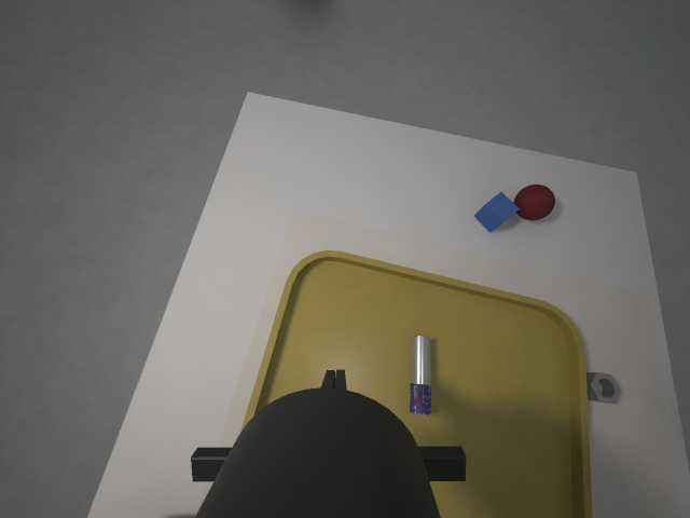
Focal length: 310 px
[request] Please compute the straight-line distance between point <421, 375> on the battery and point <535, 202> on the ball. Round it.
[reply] About 22cm.
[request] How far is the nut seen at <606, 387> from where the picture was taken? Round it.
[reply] 30cm.
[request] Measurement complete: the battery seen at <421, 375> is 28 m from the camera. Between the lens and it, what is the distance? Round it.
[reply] 28 m can't be right. It looks like about 28cm.
